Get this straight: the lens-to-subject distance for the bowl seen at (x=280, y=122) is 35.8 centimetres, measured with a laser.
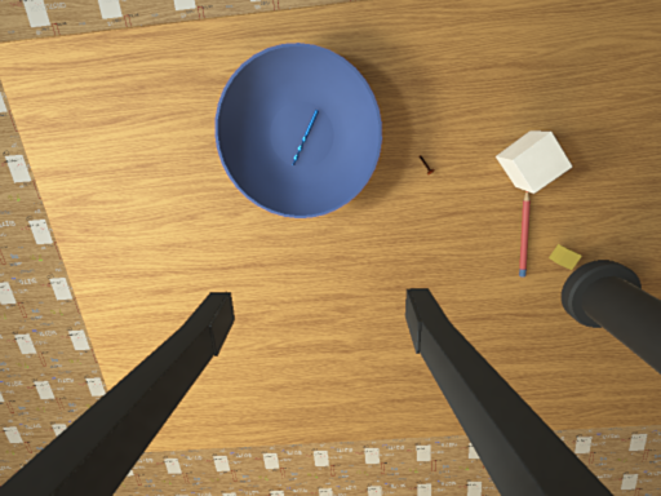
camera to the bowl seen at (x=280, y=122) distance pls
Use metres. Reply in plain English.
0.358m from the camera.

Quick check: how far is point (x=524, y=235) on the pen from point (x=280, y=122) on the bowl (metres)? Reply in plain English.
Straight line: 0.273m.

